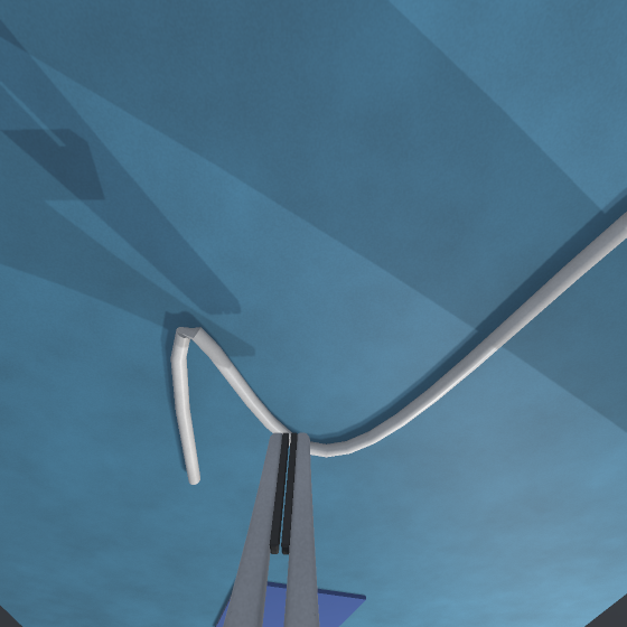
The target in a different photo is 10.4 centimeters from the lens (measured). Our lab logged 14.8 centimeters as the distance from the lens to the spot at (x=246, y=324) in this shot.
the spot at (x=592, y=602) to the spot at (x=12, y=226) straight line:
52.3 centimeters.
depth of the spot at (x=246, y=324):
14.8 centimeters.
